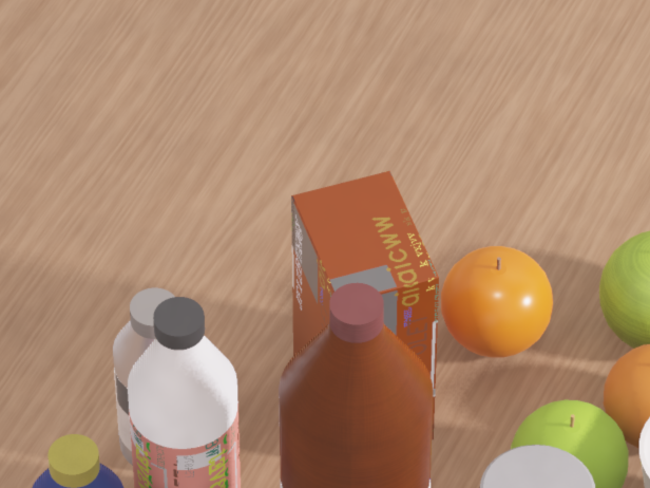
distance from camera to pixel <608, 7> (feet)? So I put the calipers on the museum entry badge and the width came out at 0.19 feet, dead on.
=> 8.4 feet
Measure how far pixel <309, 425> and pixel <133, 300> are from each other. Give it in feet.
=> 0.8 feet
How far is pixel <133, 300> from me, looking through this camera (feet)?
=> 7.3 feet
